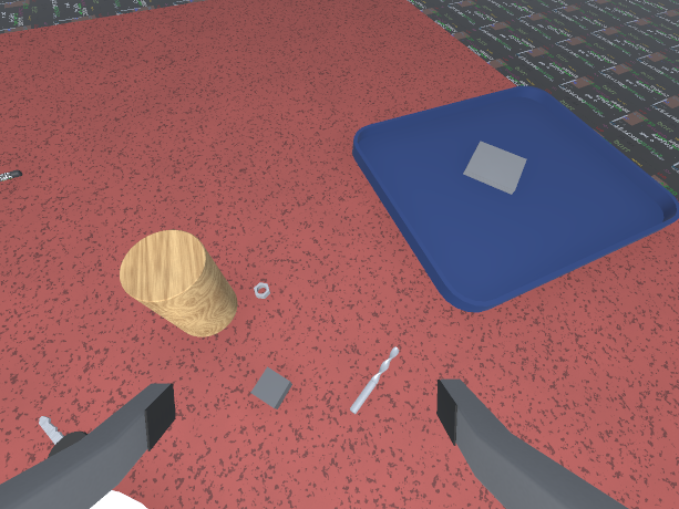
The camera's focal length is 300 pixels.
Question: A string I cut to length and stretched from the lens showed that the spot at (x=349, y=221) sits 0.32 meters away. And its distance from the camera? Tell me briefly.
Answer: 0.32 meters.

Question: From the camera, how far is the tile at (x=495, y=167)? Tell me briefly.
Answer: 0.358 meters from the camera.

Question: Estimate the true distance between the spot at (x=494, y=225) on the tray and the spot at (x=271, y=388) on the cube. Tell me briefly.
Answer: It comes to 0.275 meters.

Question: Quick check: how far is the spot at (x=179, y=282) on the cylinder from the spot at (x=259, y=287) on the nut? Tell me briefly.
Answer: It comes to 0.094 meters.

